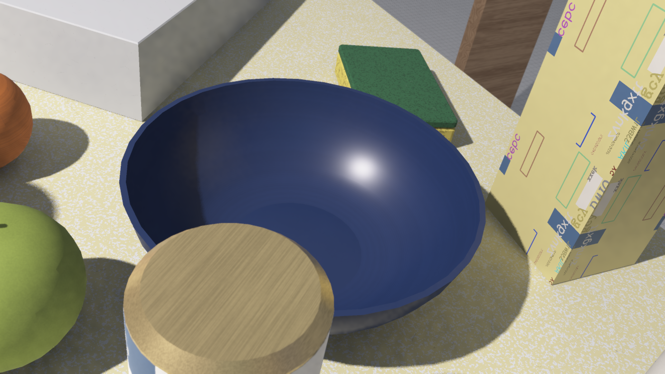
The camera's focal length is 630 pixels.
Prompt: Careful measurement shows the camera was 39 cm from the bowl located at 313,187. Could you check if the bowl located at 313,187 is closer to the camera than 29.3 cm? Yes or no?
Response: No.

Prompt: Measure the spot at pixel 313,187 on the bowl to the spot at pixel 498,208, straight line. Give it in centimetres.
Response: 11.8

